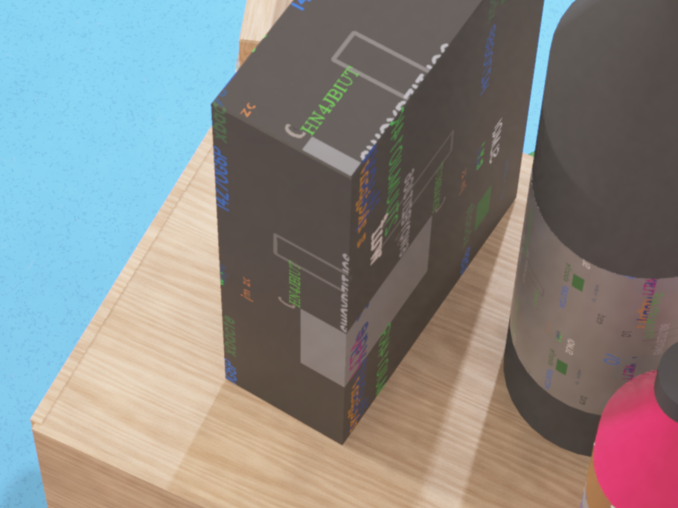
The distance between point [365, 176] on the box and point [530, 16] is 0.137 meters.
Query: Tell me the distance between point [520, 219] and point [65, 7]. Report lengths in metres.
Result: 0.704
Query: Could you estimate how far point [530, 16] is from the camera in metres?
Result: 1.011
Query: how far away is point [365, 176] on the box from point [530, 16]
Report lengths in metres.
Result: 0.137
